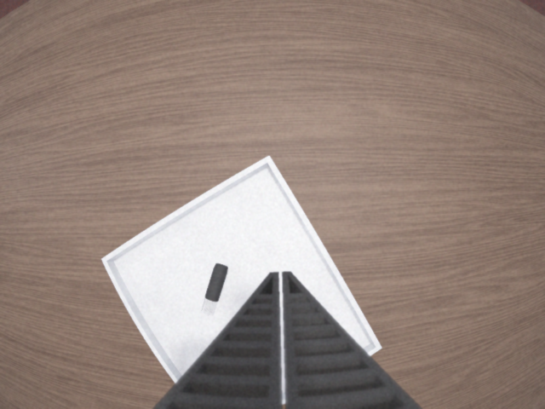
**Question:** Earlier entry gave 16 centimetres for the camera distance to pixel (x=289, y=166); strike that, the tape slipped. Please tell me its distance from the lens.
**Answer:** 26 centimetres

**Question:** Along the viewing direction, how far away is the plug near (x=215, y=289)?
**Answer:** 23 centimetres

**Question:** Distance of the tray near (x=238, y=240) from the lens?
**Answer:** 25 centimetres

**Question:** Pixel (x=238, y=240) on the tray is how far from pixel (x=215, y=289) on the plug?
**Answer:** 5 centimetres

